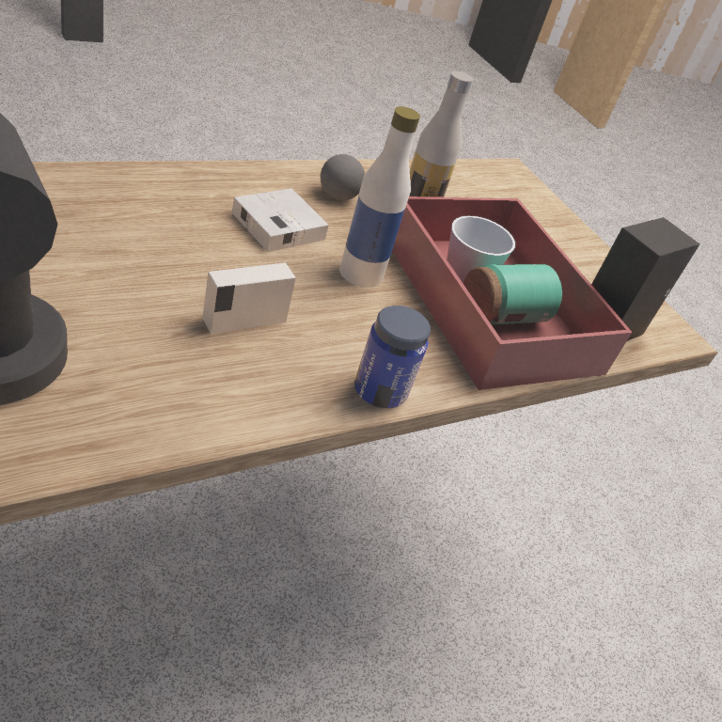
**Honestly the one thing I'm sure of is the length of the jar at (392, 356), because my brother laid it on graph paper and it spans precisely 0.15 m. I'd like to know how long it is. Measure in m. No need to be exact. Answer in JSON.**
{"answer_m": 0.15}

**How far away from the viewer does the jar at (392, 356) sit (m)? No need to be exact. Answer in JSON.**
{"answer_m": 1.03}

